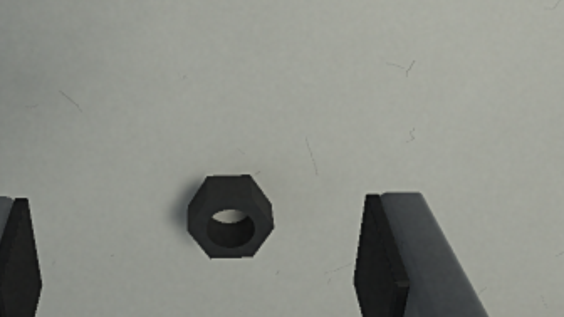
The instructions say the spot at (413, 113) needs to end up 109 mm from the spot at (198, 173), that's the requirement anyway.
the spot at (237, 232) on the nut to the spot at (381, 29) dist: 108 mm
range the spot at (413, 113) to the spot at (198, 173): 93 mm
